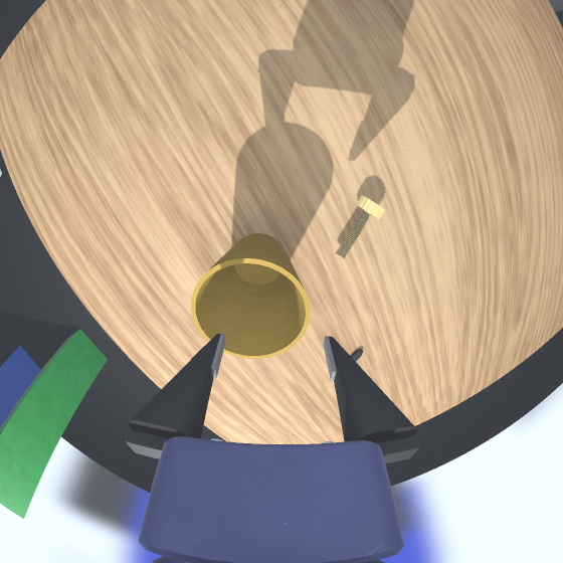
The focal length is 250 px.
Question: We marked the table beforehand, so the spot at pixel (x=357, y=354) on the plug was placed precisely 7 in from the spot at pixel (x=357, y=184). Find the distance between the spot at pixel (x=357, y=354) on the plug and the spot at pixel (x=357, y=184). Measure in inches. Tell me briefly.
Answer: I get 7 in.

